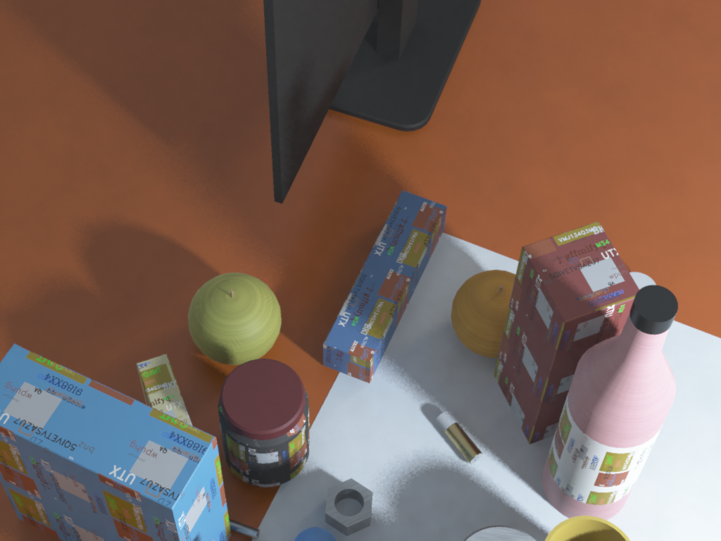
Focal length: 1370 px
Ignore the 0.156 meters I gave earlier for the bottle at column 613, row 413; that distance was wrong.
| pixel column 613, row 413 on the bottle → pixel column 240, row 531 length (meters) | 0.341 |
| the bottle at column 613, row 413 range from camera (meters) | 1.013 |
